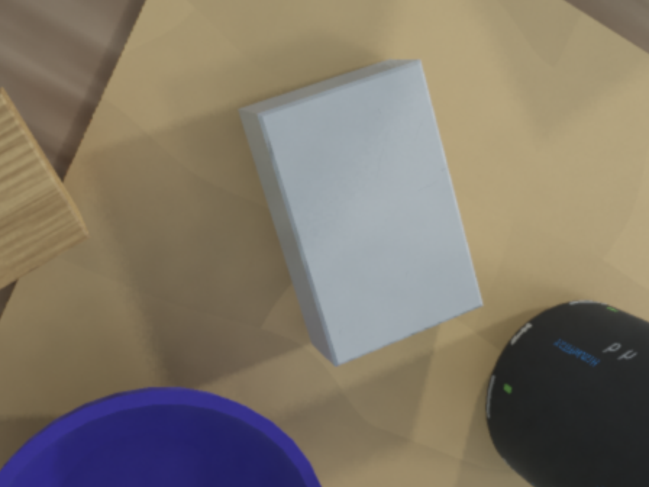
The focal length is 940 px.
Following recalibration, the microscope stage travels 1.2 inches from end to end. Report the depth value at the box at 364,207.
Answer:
8.4 inches
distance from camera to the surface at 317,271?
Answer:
8.4 inches
